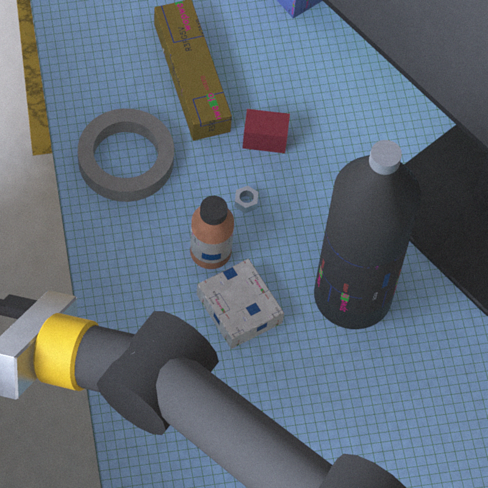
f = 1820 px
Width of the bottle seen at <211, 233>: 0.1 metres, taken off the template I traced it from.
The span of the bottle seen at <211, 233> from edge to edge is 0.1 metres.
